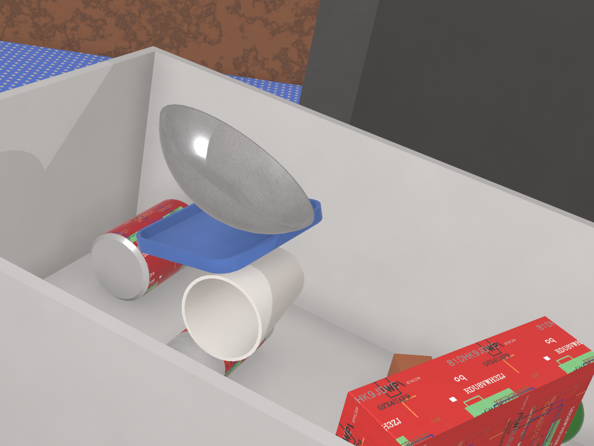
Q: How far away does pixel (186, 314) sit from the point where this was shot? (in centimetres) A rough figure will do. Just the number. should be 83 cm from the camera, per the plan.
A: 74
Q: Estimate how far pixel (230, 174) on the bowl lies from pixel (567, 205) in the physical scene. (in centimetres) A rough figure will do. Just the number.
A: 36
